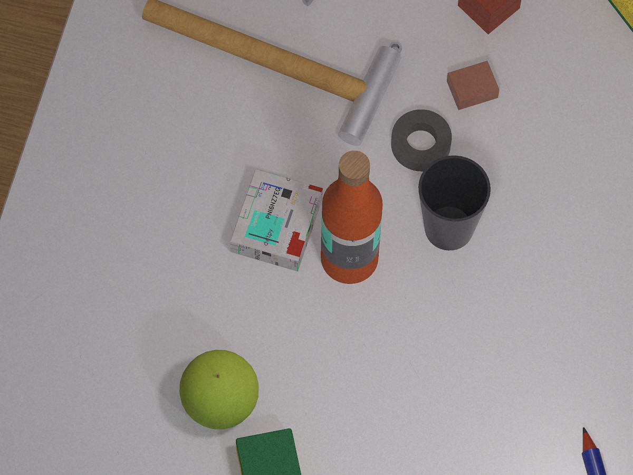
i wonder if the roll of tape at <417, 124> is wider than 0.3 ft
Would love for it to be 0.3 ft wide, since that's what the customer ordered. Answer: No
